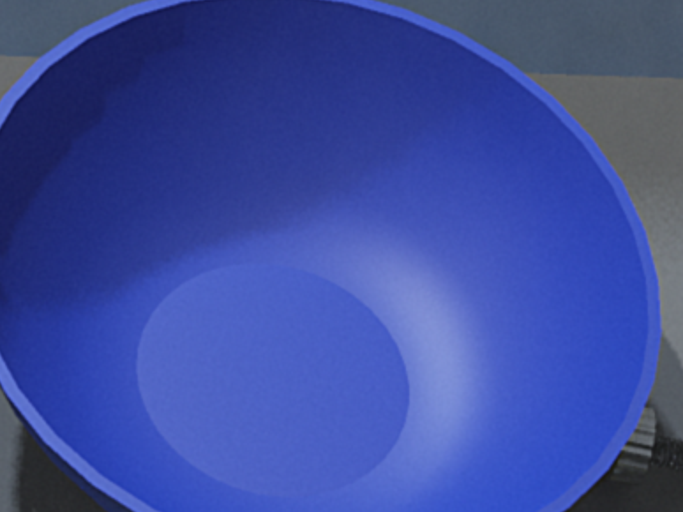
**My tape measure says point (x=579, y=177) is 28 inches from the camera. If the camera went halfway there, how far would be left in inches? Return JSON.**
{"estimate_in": 14}

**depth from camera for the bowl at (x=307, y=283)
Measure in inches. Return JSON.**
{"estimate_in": 28.7}

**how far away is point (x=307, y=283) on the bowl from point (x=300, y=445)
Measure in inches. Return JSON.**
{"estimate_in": 1.9}

